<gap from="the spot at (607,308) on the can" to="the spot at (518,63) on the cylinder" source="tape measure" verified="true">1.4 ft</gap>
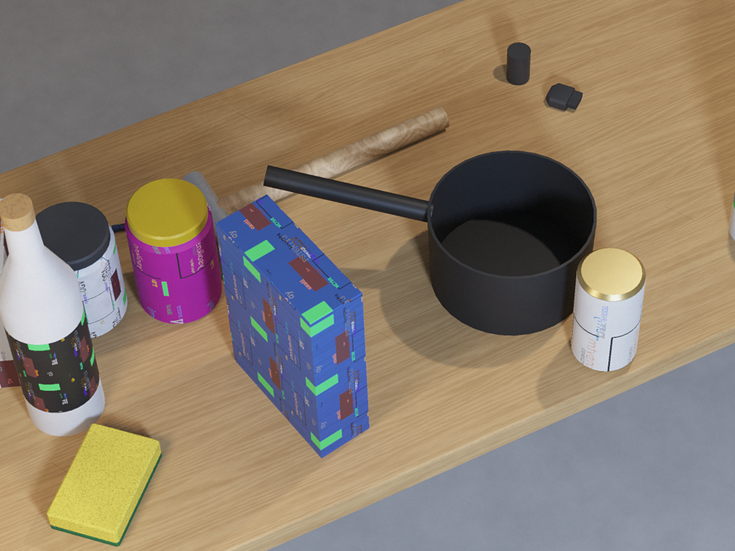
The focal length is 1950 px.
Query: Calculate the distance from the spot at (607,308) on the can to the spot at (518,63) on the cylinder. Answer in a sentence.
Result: Between the spot at (607,308) on the can and the spot at (518,63) on the cylinder, the distance is 1.4 ft.
